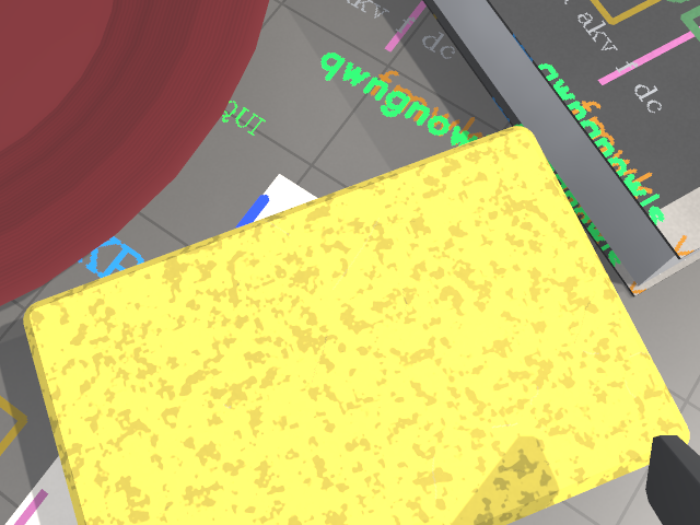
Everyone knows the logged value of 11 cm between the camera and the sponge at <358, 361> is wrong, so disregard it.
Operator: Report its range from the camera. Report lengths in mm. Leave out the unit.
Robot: 142
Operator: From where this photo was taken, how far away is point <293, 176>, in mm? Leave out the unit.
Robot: 192
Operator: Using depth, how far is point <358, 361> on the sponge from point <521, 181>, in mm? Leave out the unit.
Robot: 47
